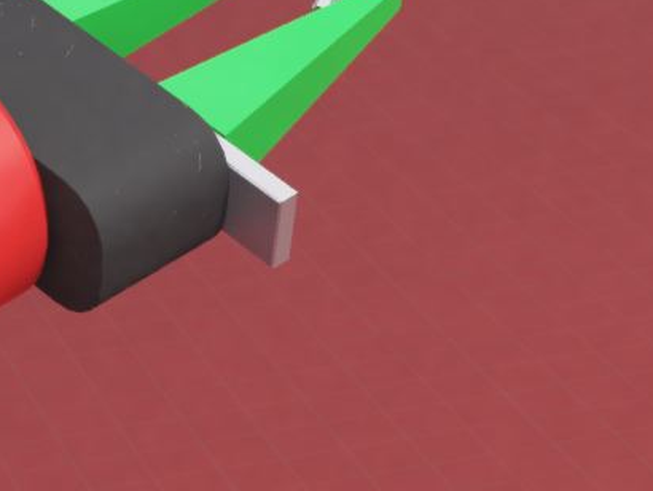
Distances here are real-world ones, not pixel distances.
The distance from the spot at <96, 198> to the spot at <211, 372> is 27.2 in.
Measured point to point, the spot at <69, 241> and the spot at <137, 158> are 1 in apart.
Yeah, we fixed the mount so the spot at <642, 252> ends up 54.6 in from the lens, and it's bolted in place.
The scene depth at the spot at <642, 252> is 54.6 in.
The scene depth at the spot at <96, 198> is 24.6 in.
